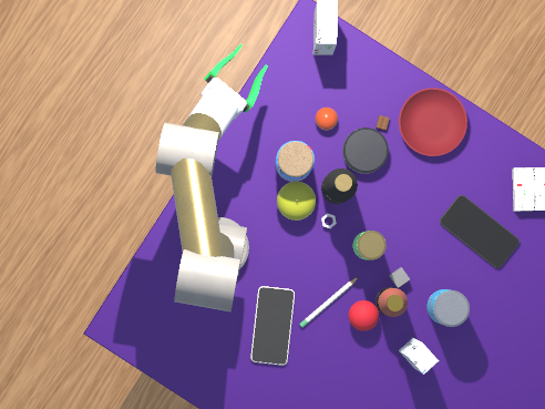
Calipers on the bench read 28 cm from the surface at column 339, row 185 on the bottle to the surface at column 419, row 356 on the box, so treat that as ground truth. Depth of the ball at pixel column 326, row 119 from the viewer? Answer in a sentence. The depth is 260 cm.
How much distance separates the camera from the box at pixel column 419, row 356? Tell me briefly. Depth: 248 cm.
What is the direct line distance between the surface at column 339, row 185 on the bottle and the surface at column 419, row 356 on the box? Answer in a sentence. You said it's 28 cm.
